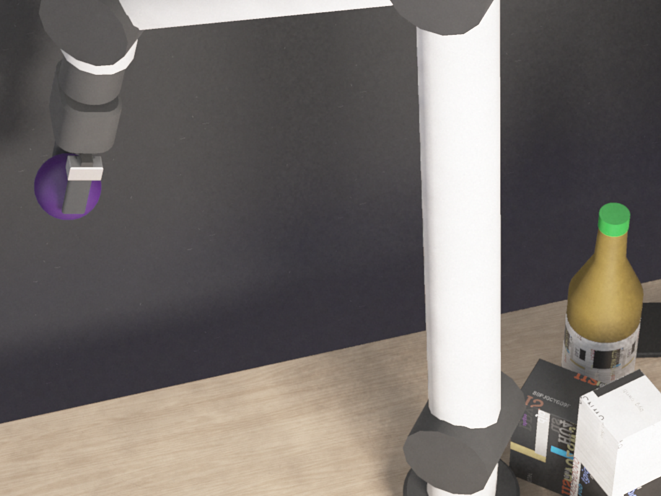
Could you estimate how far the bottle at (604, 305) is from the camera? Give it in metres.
2.64 m.
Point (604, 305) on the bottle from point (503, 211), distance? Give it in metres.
0.41 m.
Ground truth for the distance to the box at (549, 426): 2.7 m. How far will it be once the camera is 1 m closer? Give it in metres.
1.7 m.
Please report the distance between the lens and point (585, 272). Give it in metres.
2.68 m.
